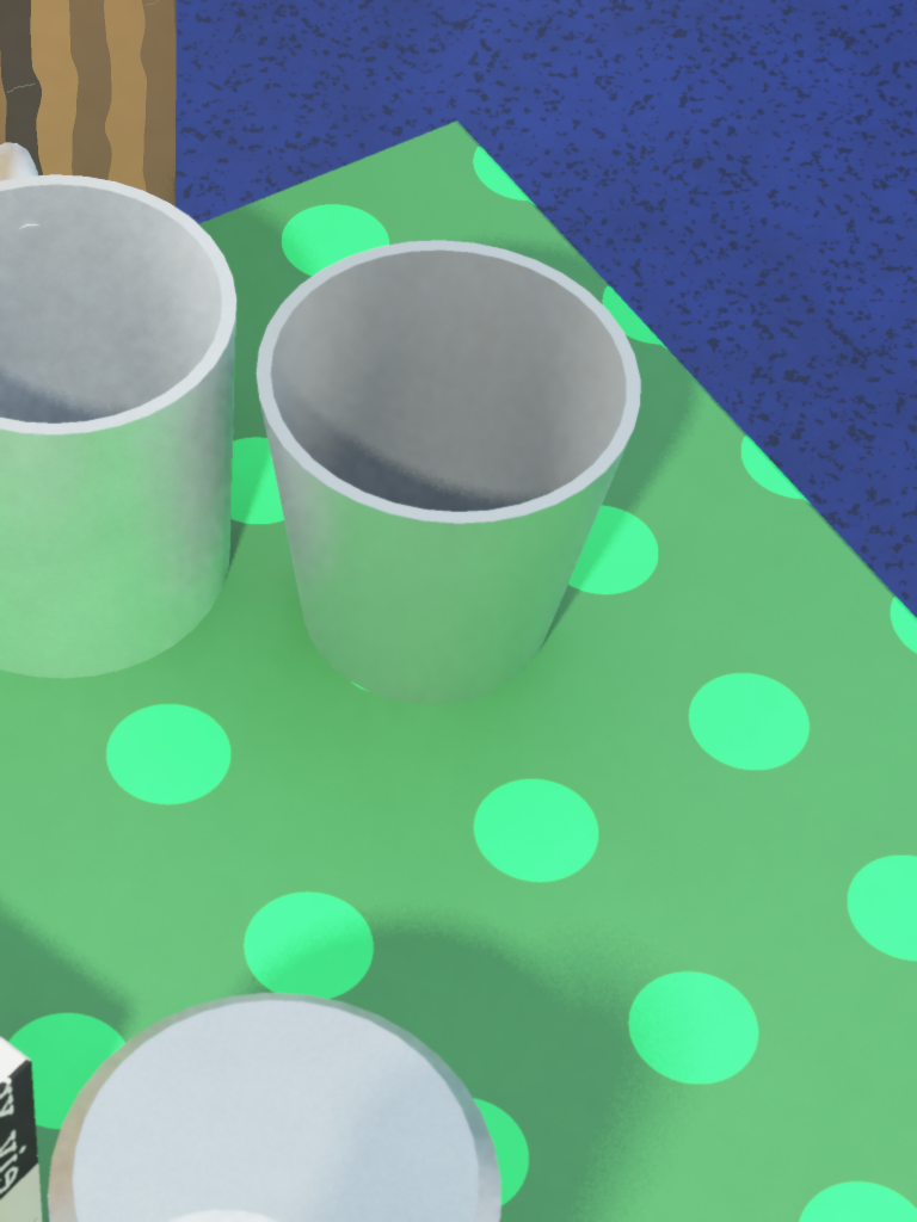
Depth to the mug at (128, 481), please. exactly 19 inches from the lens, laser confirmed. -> 19 inches
